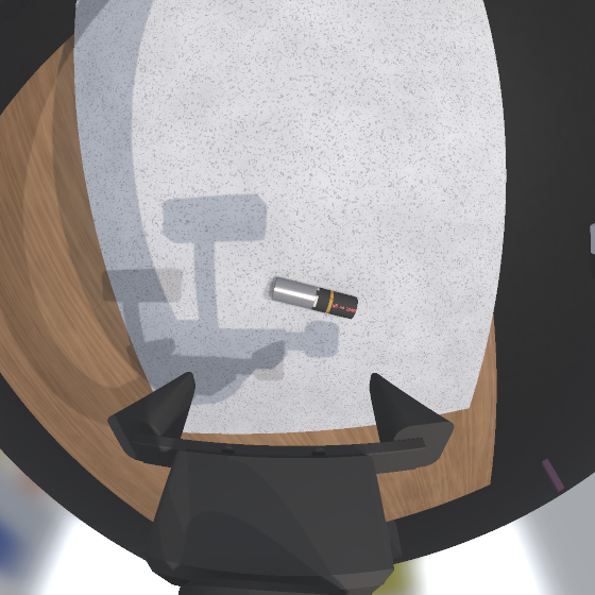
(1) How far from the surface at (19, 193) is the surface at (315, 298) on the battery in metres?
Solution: 0.31 metres
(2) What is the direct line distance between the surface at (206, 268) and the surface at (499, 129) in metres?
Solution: 0.27 metres
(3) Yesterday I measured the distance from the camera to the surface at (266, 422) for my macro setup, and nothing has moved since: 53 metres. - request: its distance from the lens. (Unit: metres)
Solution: About 0.31 metres, going by the photo. Is 53 metres a typo?
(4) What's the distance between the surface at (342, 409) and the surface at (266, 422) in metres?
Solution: 0.08 metres
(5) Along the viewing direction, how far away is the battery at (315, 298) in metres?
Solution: 0.23 metres
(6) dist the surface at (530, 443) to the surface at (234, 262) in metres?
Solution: 2.69 metres
